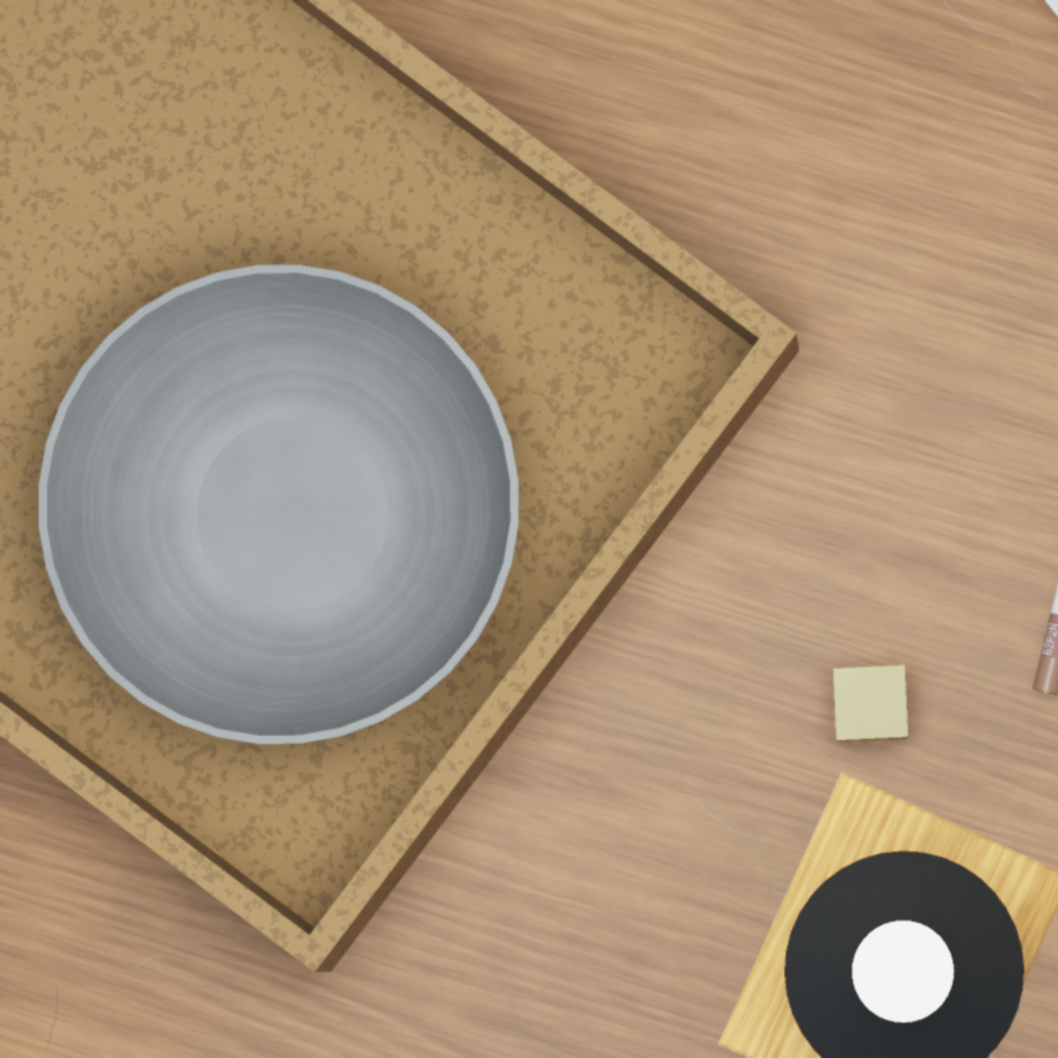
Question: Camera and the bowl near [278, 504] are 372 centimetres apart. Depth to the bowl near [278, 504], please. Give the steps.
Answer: Depth = 372.0 cm (given)
Answer: 372.0 cm
